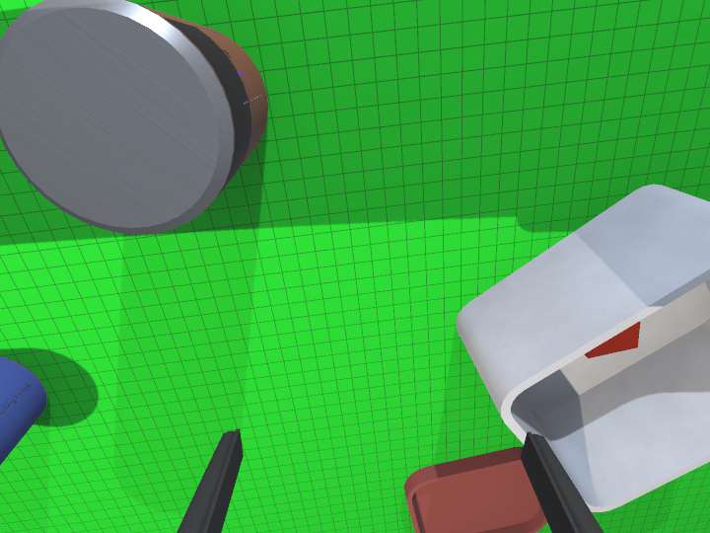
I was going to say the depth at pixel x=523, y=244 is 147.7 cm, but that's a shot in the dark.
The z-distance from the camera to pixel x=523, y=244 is 28.3 cm.
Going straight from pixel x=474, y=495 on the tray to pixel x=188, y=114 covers 40.3 cm.
